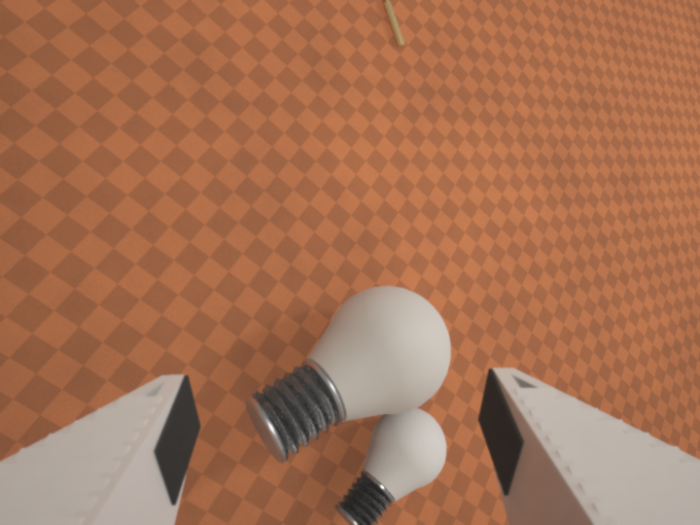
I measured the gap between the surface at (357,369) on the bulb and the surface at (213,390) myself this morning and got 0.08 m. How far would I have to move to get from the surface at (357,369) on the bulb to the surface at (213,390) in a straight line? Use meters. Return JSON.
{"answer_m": 0.08}
